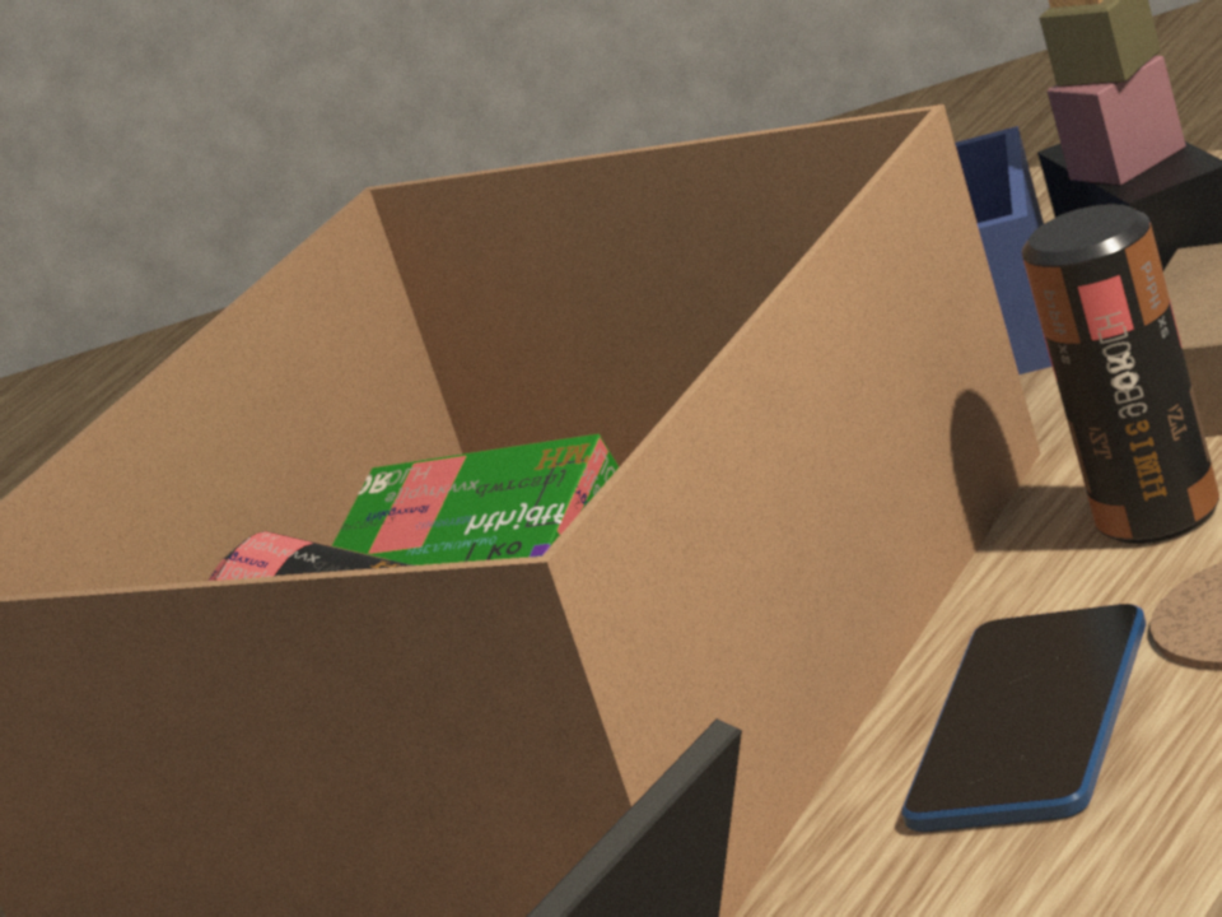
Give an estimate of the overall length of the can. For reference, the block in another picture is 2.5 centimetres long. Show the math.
Distance from the camera ≈ 134.7 cm
Edge pixels: (1078, 211), (1163, 539)
Span in the image = sqrt((1163 - 1078)^2 + (539 - 211)^2) = 339 px
Focal length ≈ 3280 px
True span = distance from the camera * span in the image / focal length = 134.7 * 339 / 3280 = 13.9 cm
